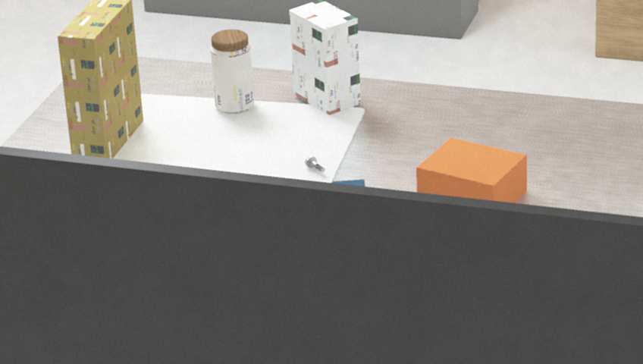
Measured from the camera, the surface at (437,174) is 3 m away.
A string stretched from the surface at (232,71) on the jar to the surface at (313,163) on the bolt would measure 0.25 m.
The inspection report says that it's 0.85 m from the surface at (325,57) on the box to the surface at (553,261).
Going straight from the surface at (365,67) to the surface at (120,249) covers 2.26 m.
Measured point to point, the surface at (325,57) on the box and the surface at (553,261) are 0.85 m apart.
